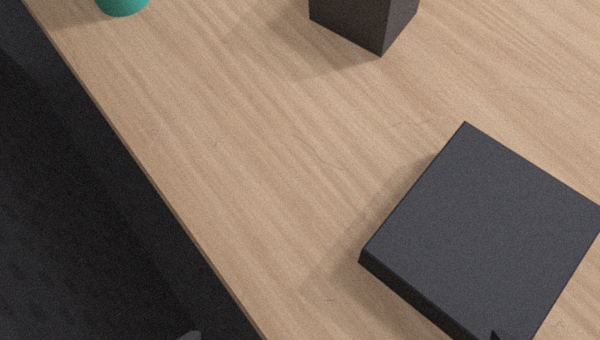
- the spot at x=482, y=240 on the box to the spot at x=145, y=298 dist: 68.8 cm
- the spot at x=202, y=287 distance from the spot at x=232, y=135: 81.1 cm
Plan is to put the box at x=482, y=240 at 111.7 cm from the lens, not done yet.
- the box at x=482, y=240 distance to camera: 17.1 cm
